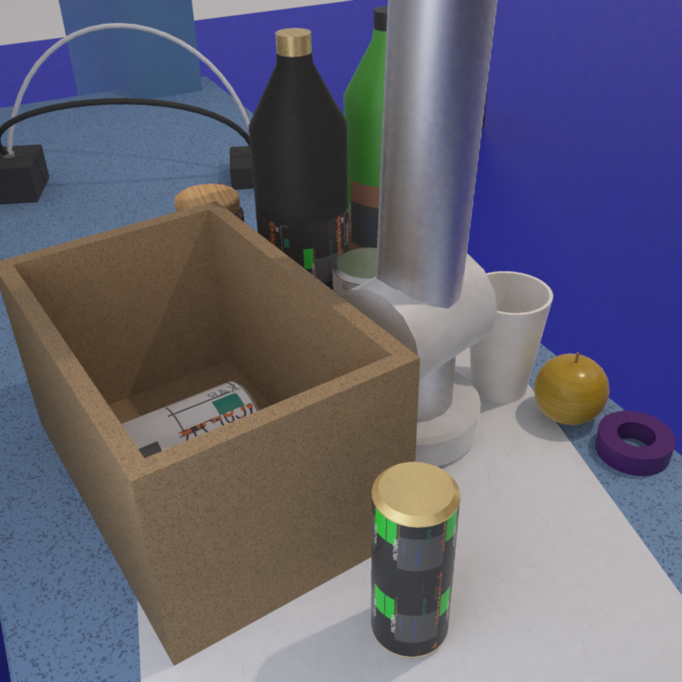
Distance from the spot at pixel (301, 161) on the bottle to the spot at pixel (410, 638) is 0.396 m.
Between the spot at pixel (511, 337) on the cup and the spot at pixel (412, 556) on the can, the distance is 0.282 m.
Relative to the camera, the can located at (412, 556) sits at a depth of 0.471 m.
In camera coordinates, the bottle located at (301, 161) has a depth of 0.687 m.
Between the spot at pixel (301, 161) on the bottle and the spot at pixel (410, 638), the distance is 0.396 m.
